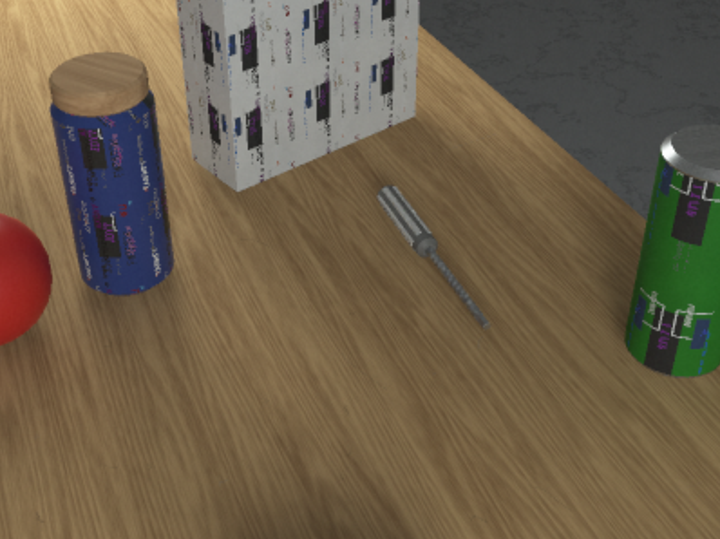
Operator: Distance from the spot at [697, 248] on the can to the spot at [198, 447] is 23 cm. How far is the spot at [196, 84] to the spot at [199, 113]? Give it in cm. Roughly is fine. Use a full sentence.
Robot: The segment joining the spot at [196, 84] and the spot at [199, 113] has a length of 2 cm.
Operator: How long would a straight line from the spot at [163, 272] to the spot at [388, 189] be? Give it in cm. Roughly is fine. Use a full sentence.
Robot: The vector from the spot at [163, 272] to the spot at [388, 189] has a length of 14 cm.
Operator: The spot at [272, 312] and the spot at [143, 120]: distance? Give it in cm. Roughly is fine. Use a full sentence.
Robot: Measured point to point, the spot at [272, 312] and the spot at [143, 120] are 12 cm apart.
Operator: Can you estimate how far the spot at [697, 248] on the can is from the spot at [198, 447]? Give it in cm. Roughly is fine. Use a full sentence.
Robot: The straight-line distance between the spot at [697, 248] on the can and the spot at [198, 447] is 23 cm.
